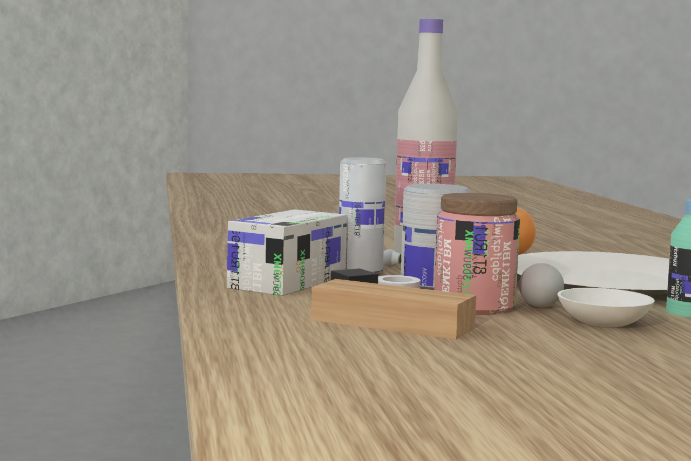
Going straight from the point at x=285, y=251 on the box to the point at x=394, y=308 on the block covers 185 millimeters.
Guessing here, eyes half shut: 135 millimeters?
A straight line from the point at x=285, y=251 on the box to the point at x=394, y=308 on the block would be 185 millimeters long.
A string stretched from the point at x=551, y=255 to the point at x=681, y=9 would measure 2732 millimeters.
